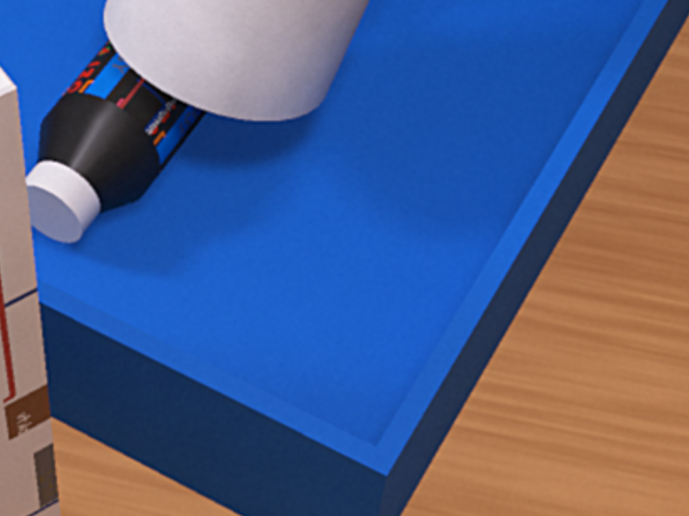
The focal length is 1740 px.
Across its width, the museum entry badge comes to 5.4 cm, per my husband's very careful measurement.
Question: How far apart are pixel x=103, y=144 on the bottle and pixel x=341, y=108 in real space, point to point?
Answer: roughly 12 cm

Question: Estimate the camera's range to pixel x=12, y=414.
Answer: roughly 40.5 cm

